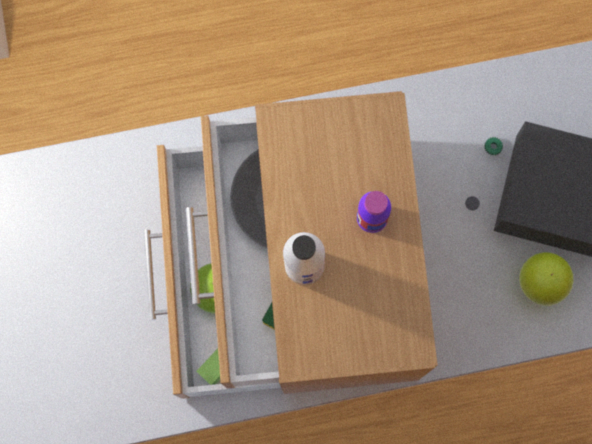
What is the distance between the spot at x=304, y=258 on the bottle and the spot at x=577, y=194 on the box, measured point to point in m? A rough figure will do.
0.6 metres

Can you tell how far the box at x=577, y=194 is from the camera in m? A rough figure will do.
1.8 metres

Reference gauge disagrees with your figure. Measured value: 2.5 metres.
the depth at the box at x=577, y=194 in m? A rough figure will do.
2.5 metres

